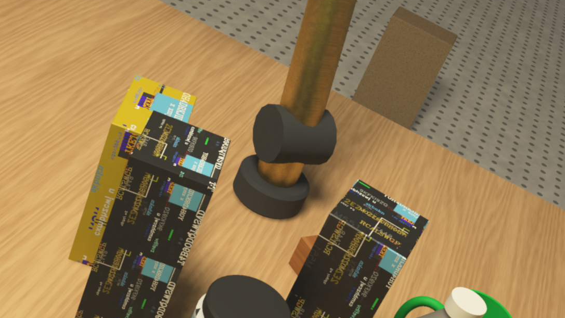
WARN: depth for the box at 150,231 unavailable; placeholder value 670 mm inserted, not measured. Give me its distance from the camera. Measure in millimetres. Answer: It's about 699 mm away.
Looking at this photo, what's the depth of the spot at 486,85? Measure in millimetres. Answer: Depth: 3325 mm.
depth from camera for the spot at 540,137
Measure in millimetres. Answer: About 3112 mm from the camera.
